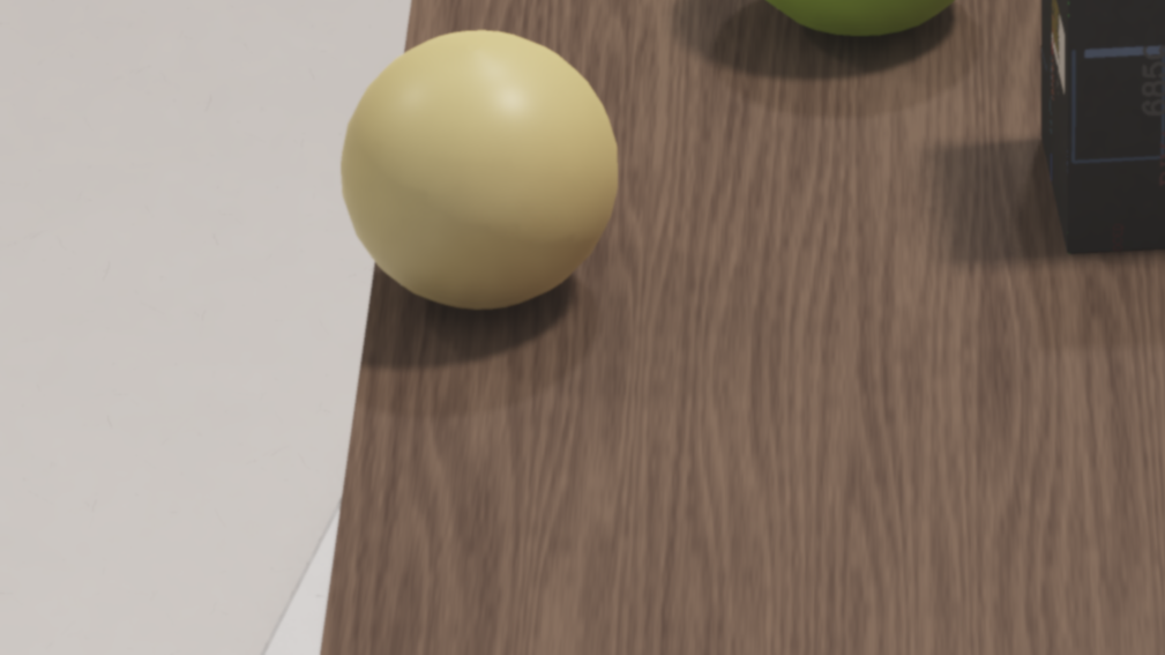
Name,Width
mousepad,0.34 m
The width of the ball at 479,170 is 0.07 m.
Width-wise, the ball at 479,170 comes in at 0.07 m.
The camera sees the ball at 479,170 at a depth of 1.54 m.
